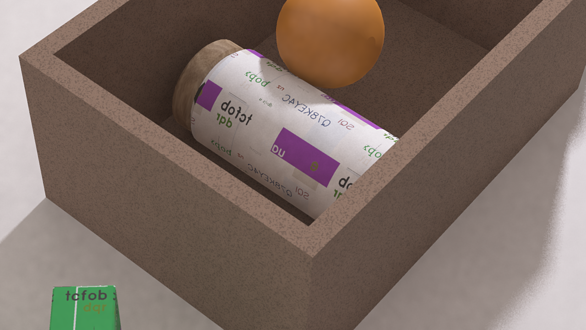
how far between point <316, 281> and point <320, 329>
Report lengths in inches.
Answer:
Roughly 2.1 in
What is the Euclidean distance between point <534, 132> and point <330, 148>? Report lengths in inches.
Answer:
Roughly 6.6 in
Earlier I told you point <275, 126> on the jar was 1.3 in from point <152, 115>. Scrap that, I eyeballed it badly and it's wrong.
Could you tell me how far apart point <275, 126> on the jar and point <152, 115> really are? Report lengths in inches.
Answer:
Roughly 4 in
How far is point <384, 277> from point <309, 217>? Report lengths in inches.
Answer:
Roughly 2.9 in
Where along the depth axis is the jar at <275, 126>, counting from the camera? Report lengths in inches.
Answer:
Roughly 26 in
